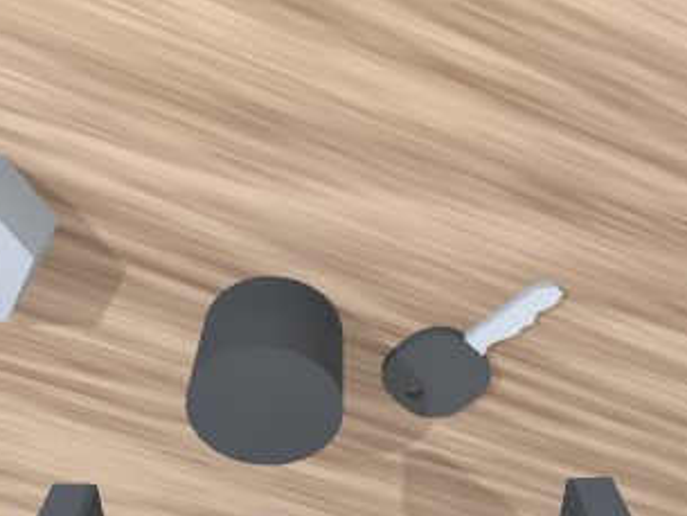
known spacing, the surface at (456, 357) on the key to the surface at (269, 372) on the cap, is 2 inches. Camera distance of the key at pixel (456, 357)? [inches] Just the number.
7.3
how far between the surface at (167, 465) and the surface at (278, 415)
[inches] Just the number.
2.4
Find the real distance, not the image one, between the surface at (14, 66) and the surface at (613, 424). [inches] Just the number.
6.6
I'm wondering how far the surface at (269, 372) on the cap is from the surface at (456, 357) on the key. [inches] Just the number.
2
